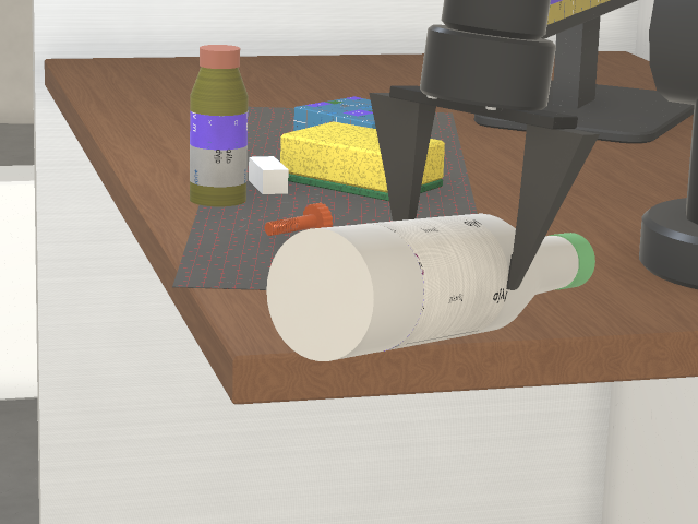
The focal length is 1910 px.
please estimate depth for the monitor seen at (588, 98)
It's 180.7 cm away.

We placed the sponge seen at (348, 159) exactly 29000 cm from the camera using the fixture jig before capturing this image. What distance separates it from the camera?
It looks closer to 146.2 cm, so I'd double-check that 29000 cm.

